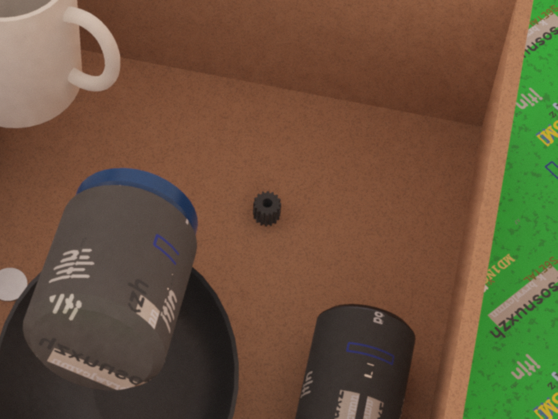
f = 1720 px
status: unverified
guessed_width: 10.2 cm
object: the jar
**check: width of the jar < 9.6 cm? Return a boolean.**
True

